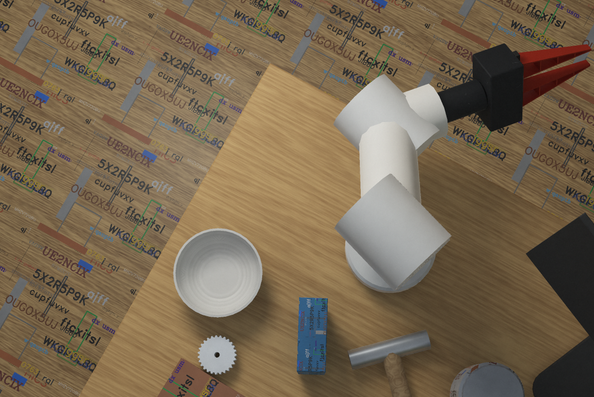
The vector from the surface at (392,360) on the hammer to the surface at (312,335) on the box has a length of 18 centimeters.
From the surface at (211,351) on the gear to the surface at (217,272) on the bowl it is 11 centimeters.
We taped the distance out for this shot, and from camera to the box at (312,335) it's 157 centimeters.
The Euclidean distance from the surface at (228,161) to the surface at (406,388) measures 42 centimeters.
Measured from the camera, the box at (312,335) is 157 centimeters away.
